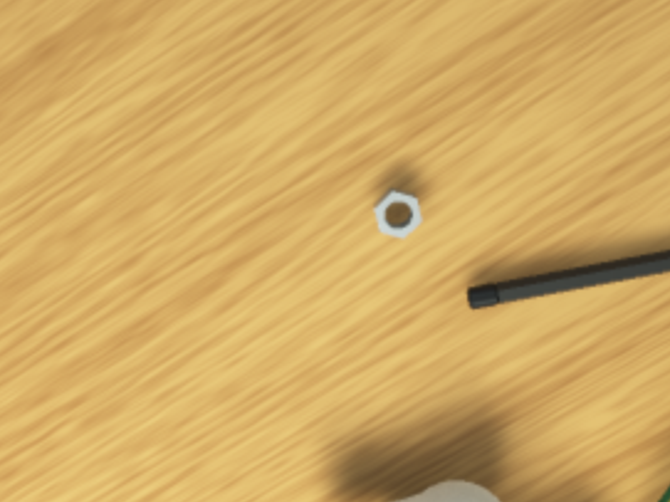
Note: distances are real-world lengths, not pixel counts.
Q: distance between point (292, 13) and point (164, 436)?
That's roughly 0.18 metres.
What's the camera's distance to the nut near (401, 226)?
Looks like 0.42 metres.
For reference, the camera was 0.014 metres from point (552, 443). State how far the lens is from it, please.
0.014 metres can't be right. It looks like about 0.45 metres.
